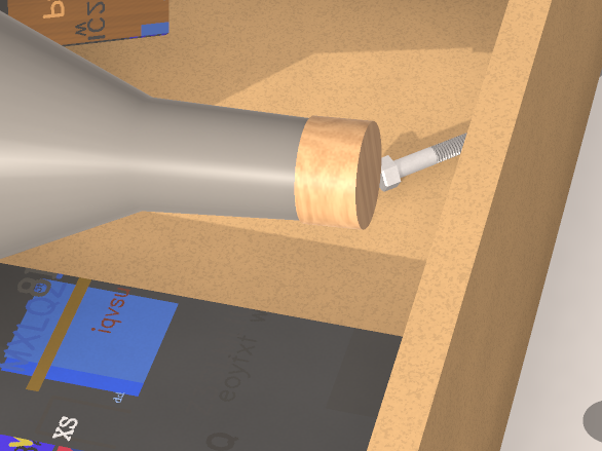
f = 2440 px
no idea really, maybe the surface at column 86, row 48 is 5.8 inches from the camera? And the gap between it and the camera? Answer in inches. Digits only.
32.4
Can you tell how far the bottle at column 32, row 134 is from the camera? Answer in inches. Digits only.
26.2
